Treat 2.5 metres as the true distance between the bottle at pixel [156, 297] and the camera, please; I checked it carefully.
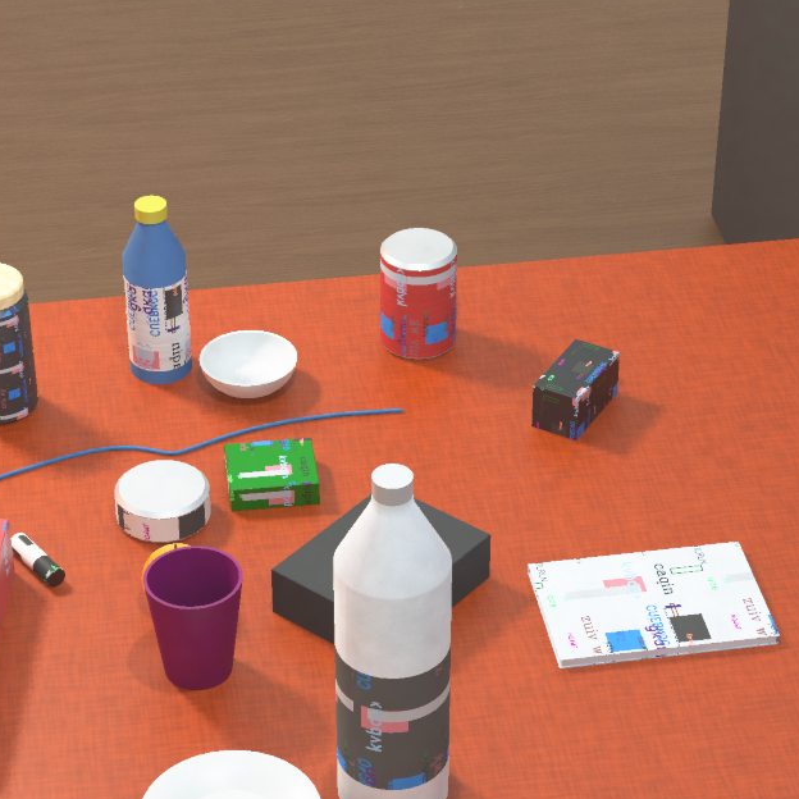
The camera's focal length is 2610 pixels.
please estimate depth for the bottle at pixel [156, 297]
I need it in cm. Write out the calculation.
Depth = 250.0 cm, as given
So the depth is 250.0 cm.
